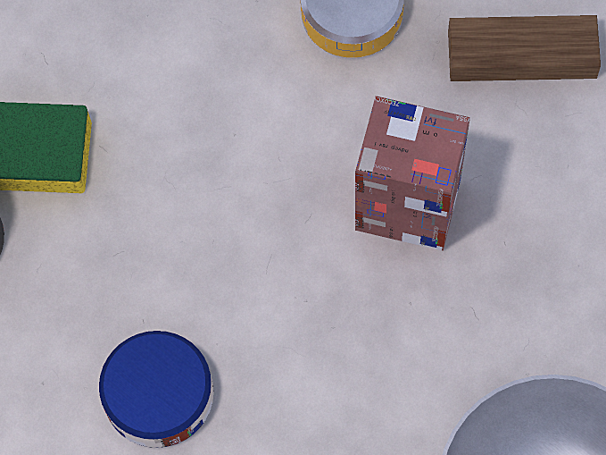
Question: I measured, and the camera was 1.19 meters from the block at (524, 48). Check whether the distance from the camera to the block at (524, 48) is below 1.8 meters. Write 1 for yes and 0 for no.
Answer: 1

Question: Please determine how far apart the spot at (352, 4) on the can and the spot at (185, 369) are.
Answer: 0.27 meters.

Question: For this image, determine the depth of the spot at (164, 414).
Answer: 1.1 meters.

